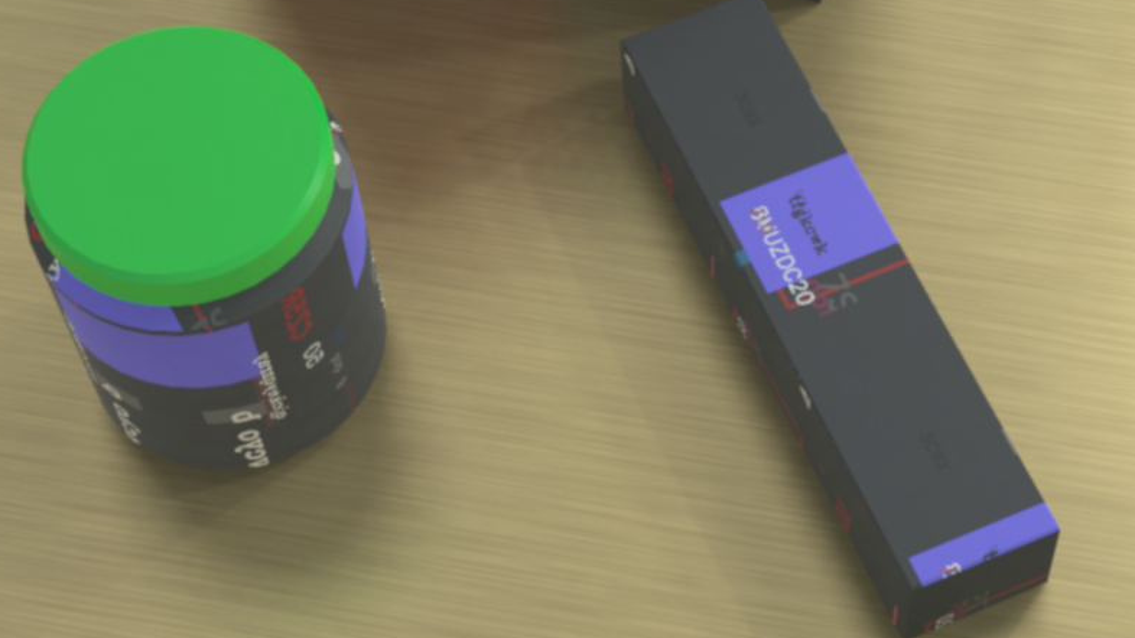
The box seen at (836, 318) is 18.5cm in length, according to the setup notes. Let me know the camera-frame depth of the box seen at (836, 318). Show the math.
Physical size ≈ 18.5 cm (your figure)
Opposite edges: (685, 16), (991, 604)
Size in pixels = sqrt((991 - 685)^2 + (604 - 16)^2) = 663 px
Focal length ≈ 2690 px
Depth = focal length * physical size / size in pixels = 2690 * 18.5 / 663 = 75.1 cm
